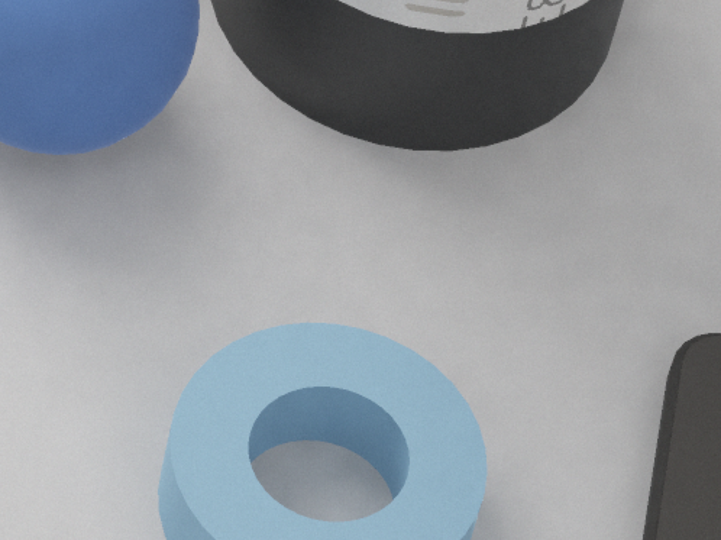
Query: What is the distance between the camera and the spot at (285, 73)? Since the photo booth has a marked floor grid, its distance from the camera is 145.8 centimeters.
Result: 145.8 centimeters
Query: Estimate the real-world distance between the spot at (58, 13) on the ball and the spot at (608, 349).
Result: 15.6 centimeters
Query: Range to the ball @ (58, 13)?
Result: 139.6 centimeters
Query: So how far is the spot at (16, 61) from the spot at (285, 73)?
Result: 8.5 centimeters
